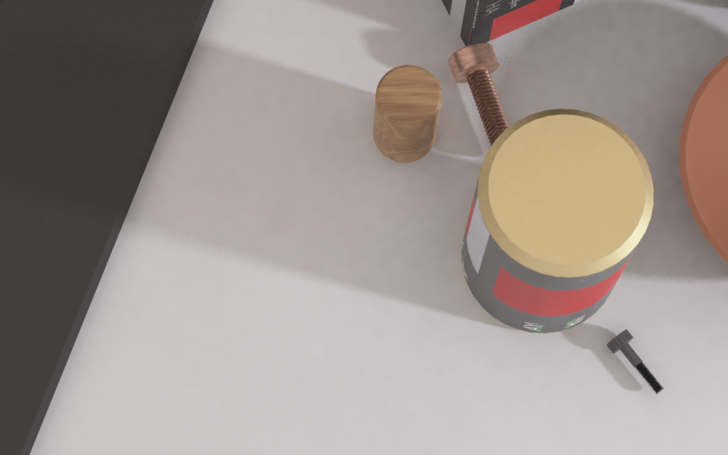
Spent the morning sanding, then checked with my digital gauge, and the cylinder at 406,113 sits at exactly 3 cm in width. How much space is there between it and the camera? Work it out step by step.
Actual size ≈ 3.0 cm, as given
Edges: (374, 111), (439, 116)
Size in the image = √((439 - 374)² + (116 - 111)²) = 65 px
Focal length ≈ 1960 px
Depth = focal length · actual size / size in the image = 1960 · 3.0 / 65 = 90.5 cm
